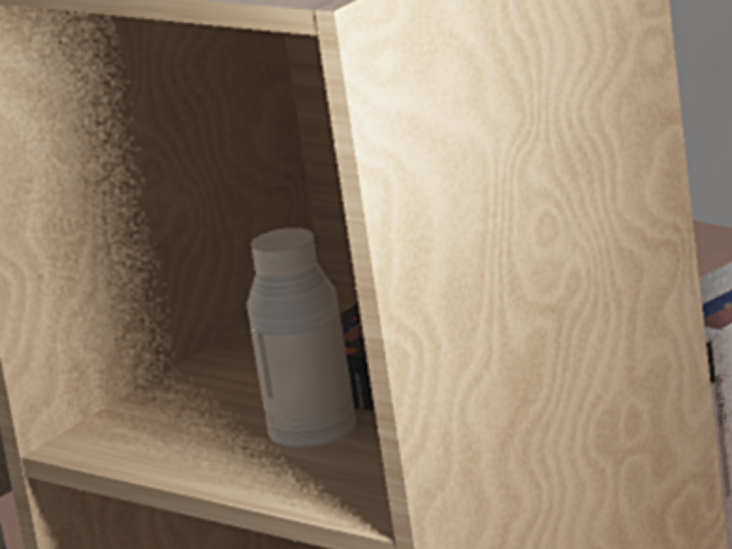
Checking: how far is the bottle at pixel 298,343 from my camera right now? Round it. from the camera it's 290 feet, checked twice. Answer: That 290 feet doesn't fit this picture. I'd estimate 5 feet.
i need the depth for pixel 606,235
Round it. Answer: 5 feet.
